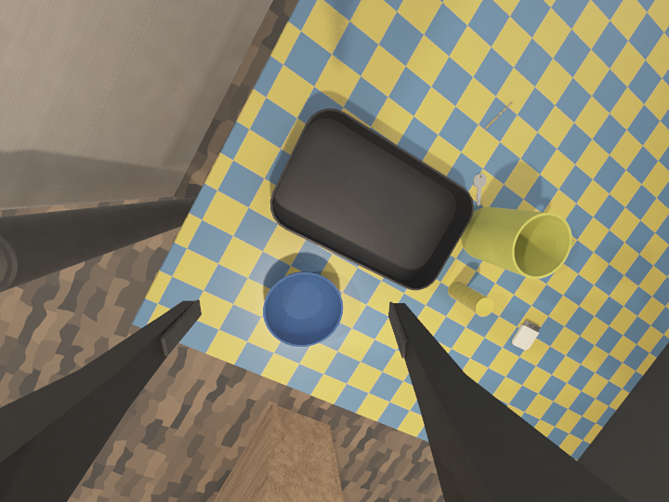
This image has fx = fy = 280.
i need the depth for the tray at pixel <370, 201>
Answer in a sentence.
The tray at pixel <370, 201> is at a depth of 40.2cm.

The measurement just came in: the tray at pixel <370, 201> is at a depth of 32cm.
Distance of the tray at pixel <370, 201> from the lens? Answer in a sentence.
The camera sees the tray at pixel <370, 201> at a depth of 32cm.

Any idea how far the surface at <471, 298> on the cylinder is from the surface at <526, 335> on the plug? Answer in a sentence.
Measured in 3D, the distance from the surface at <471, 298> on the cylinder to the surface at <526, 335> on the plug is 14.7cm.

